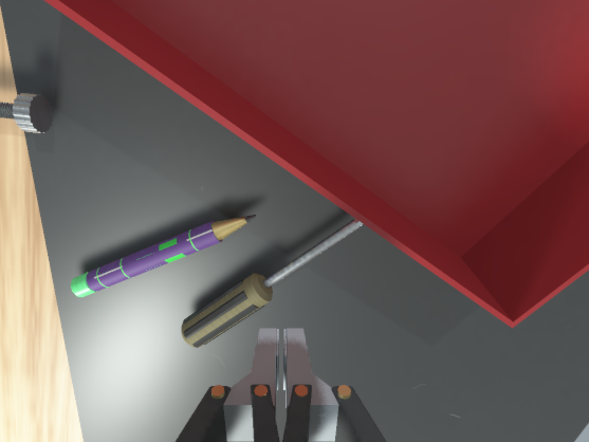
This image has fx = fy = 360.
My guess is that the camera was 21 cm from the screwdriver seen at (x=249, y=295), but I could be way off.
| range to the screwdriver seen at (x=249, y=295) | 22.1 cm. |
